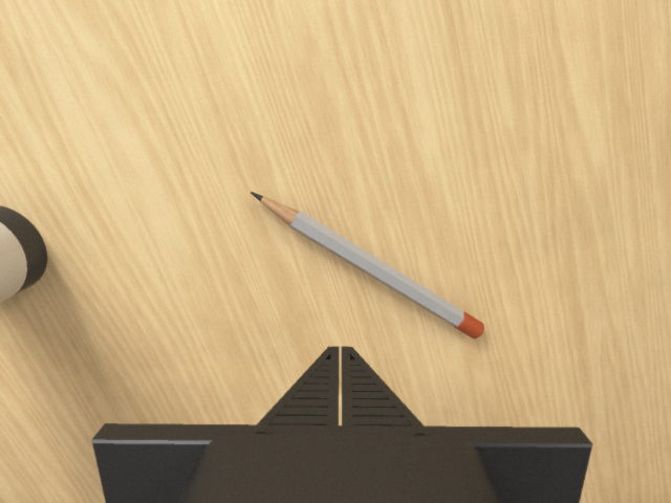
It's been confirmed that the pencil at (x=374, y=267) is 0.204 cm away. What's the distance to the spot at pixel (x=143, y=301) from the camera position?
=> 0.219m
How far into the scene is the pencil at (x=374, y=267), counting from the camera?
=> About 0.204m, going by the photo. Is 0.204 cm a typo?
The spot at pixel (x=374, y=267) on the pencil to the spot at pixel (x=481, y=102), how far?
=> 0.097m
